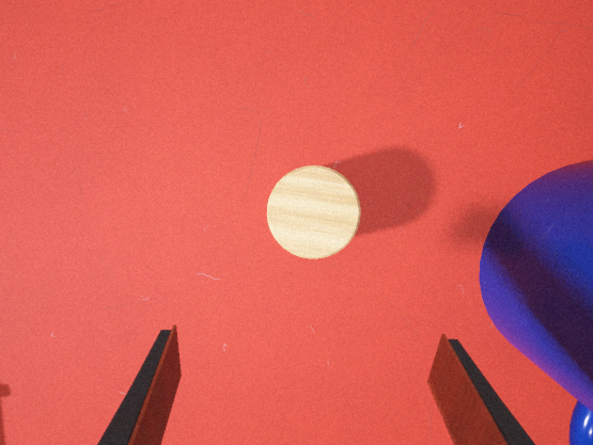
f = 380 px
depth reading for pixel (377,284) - 17 cm.
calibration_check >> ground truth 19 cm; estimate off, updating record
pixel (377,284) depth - 19 cm.
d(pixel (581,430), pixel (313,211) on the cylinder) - 14 cm.
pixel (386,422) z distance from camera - 20 cm.
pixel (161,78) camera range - 19 cm.
